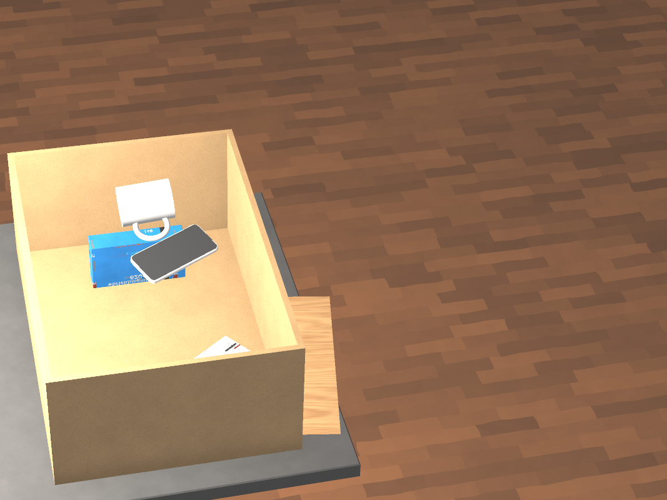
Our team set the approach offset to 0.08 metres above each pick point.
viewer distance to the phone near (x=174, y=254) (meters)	3.14
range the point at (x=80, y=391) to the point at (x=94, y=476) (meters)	0.19
